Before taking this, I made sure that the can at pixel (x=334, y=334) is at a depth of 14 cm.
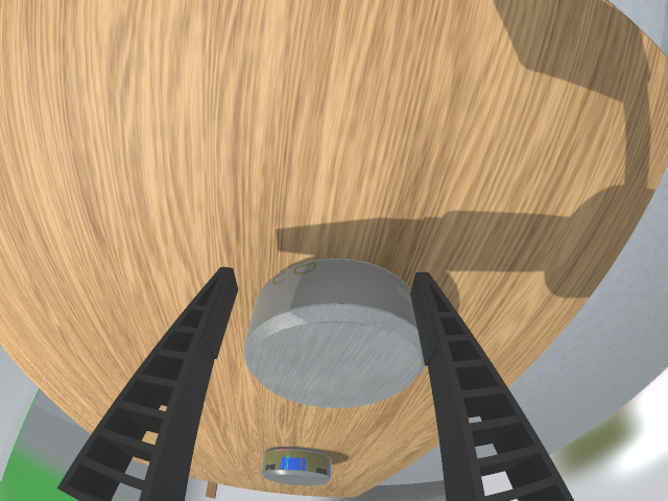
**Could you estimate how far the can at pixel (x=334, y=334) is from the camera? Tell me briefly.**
Relative to the camera, the can at pixel (x=334, y=334) sits at a depth of 14 cm.

